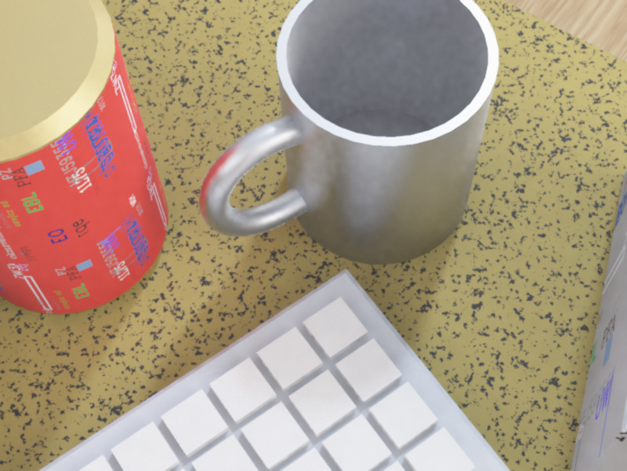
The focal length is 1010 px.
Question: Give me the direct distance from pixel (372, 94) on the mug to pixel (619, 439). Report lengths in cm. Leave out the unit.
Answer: 17.3

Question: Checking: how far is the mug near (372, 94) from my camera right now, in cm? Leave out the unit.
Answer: 39.2

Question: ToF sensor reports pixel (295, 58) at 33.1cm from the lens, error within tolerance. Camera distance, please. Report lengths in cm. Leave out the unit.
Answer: 33.1

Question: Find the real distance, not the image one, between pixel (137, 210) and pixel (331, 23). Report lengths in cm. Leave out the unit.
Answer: 9

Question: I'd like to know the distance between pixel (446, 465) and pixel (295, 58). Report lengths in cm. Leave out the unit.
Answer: 13.9

